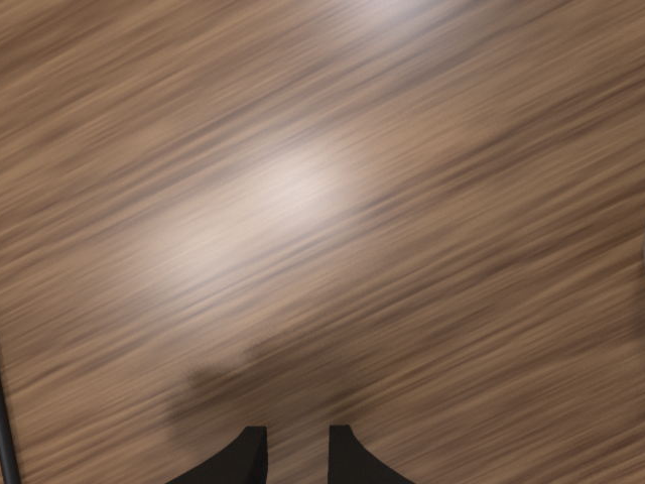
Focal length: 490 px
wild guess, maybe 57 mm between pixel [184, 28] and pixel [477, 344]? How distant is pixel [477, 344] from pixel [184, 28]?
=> Around 100 mm
